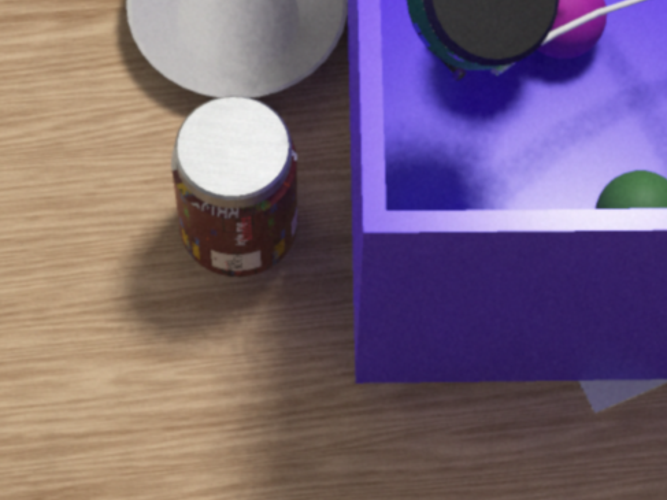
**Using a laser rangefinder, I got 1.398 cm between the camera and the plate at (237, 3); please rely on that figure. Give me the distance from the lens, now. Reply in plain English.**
About 1.398 metres, going by the photo. Is 1.398 cm a typo?

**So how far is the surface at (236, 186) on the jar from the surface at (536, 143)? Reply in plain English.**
Just about 0.234 metres.

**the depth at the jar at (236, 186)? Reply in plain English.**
I'd say 1.22 metres.

